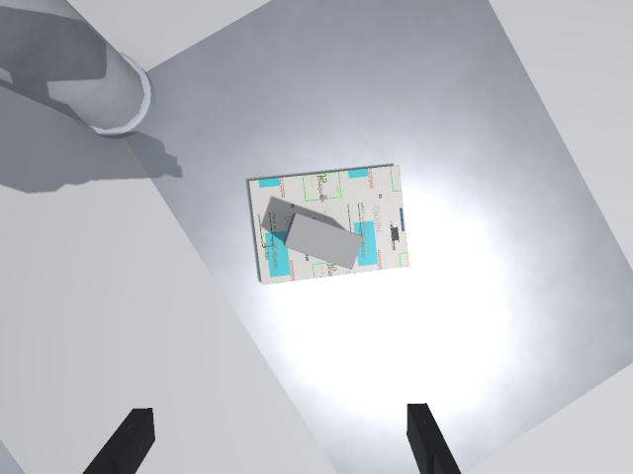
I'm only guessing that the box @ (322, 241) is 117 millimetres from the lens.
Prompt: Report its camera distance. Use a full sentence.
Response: The depth of the box @ (322, 241) is 382 millimetres.

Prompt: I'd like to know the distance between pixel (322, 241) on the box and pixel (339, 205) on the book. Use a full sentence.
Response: Going straight from pixel (322, 241) on the box to pixel (339, 205) on the book covers 86 millimetres.

